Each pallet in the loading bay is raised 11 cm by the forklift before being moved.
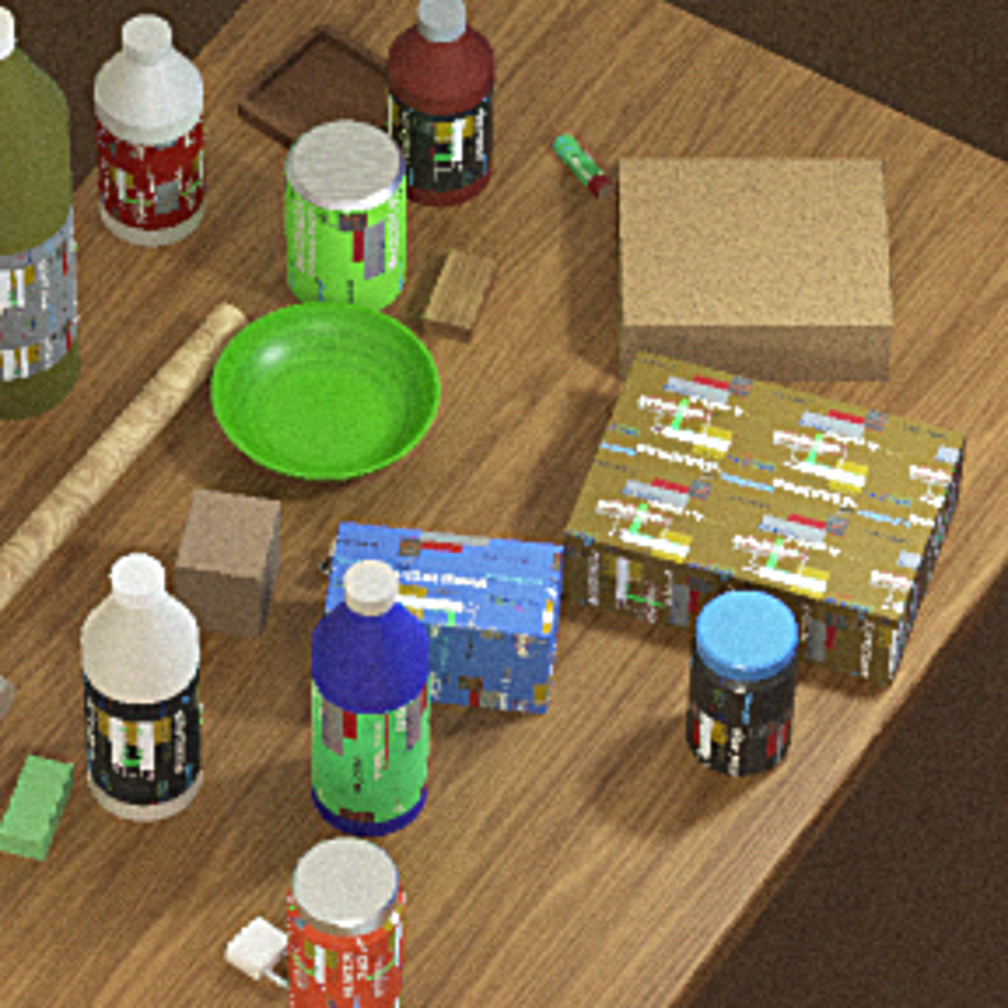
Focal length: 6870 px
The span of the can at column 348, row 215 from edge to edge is 7 cm.
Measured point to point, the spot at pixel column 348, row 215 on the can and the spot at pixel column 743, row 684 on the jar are 42 cm apart.
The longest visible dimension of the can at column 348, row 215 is 11 cm.
